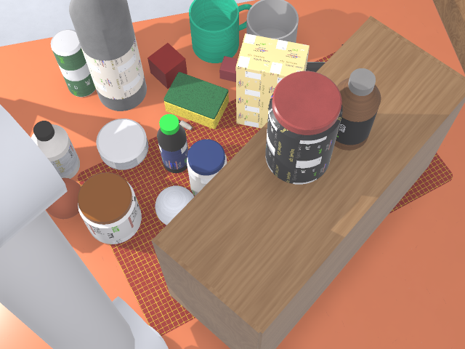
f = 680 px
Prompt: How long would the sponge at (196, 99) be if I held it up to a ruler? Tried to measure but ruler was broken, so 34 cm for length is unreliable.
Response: It comes to about 10.3 cm.

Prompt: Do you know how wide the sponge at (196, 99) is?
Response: The sponge at (196, 99): about 7.2 cm.

